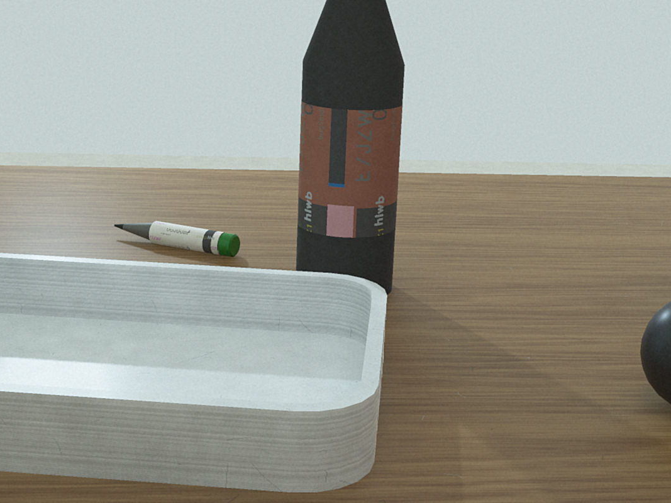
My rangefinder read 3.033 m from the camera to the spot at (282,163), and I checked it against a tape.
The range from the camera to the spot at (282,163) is 3.033 m.
